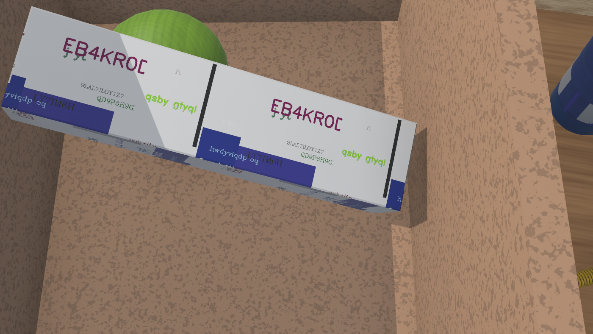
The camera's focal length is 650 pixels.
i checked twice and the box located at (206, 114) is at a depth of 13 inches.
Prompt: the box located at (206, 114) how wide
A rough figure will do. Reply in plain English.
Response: The true width of the box located at (206, 114) is 2 inches.

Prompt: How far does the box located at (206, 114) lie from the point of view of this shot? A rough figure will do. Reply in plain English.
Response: Relative to the camera, the box located at (206, 114) sits at a depth of 13 inches.

